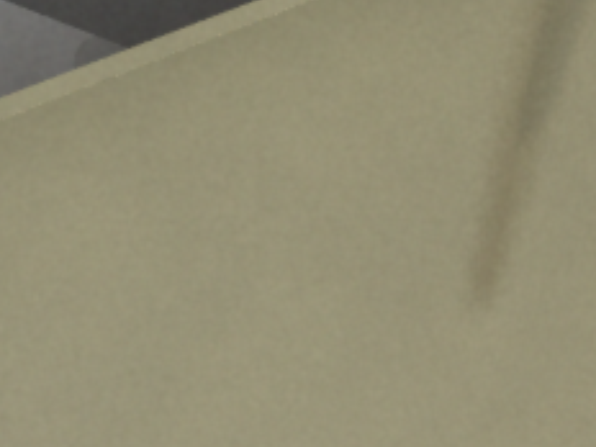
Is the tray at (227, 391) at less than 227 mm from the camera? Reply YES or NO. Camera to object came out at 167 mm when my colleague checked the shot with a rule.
YES
